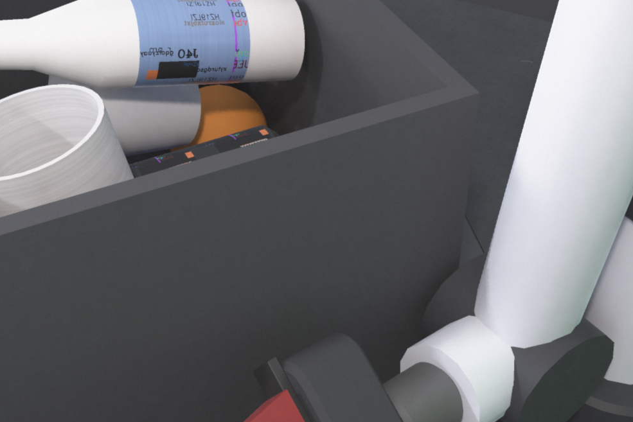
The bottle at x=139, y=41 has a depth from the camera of 23 inches.
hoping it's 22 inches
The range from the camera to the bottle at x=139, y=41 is 23 inches.
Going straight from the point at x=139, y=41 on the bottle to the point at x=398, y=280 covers 9 inches.
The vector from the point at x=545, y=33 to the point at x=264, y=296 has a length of 22 inches.
